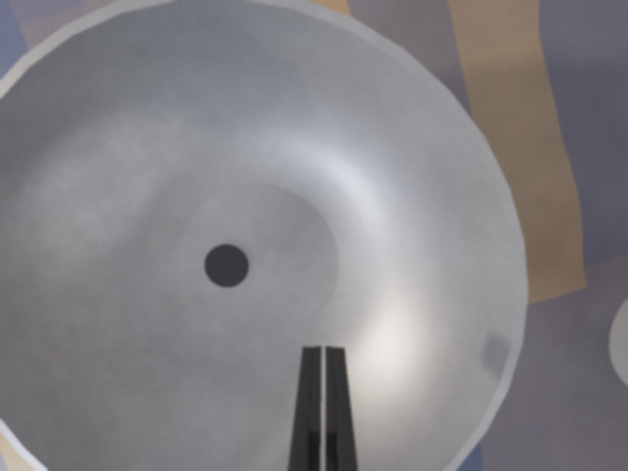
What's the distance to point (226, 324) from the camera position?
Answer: About 0.173 metres.
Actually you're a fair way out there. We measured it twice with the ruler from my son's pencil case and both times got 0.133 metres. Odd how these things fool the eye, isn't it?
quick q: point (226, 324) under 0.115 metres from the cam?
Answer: No.
